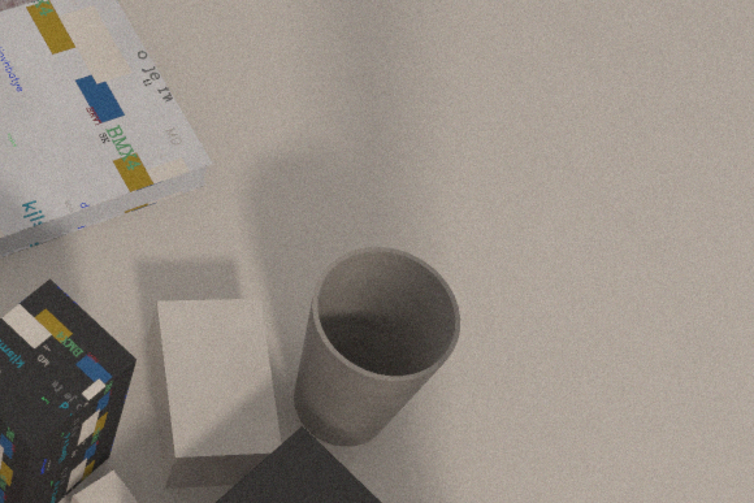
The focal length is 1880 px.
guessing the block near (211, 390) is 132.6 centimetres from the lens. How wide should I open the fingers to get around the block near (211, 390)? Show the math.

Distance ≈ 109.2 cm
Edges: (155, 397), (272, 384)
Size in pixels = √((272 − 155)² + (397 − 384)²) = 118 px
True size = distance × size in pixels / focal length = 109.2 × 118 / 1880 = 6.9 cm
